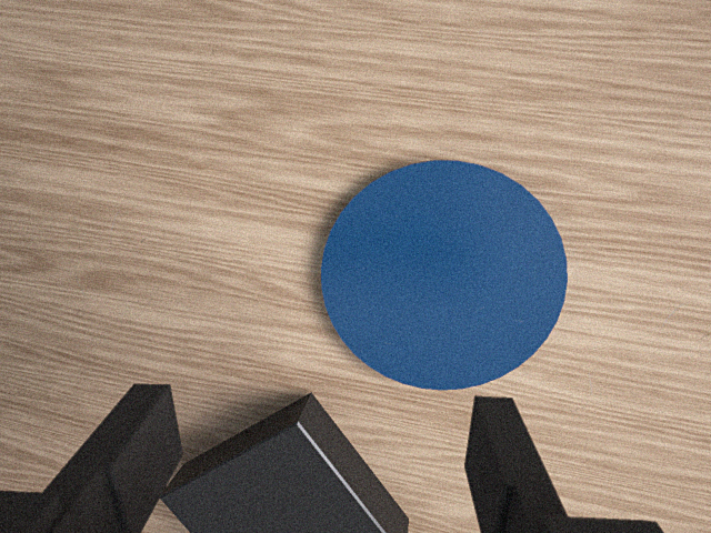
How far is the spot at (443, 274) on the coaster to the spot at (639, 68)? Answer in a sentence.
The straight-line distance between the spot at (443, 274) on the coaster and the spot at (639, 68) is 89 millimeters.
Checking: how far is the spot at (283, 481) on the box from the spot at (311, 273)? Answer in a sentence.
From the spot at (283, 481) on the box to the spot at (311, 273) it is 86 millimeters.
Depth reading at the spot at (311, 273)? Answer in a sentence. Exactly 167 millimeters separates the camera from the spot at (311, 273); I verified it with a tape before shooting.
The range from the camera to the spot at (311, 273) is 167 millimeters.
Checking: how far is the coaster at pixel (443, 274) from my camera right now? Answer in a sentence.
The coaster at pixel (443, 274) sits 154 millimeters from the camera.
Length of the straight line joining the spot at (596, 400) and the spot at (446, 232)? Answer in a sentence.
A string stretched from the spot at (596, 400) to the spot at (446, 232) would measure 90 millimeters.
